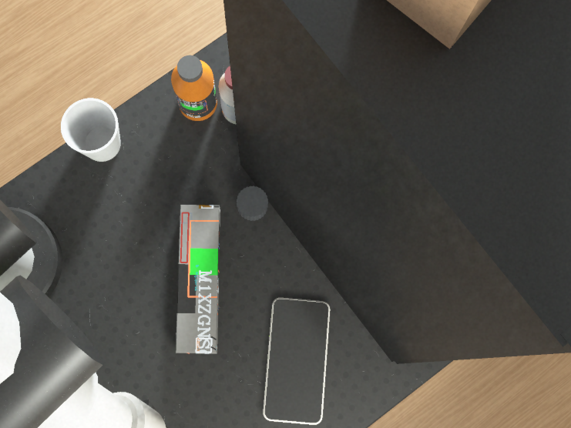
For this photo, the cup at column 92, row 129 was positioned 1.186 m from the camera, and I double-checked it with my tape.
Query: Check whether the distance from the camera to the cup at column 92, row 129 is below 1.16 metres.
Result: No.
